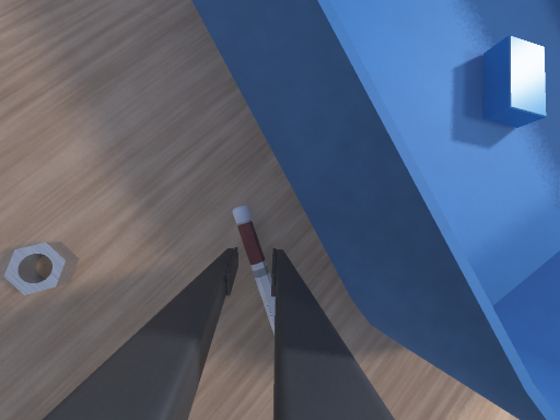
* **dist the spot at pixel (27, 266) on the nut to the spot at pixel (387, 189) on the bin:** 147 mm
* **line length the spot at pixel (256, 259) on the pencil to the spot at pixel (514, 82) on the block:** 193 mm
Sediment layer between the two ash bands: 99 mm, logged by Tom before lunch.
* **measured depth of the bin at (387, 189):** 68 mm
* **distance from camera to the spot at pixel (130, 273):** 119 mm
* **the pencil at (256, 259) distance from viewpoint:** 124 mm
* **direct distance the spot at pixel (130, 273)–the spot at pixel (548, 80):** 310 mm
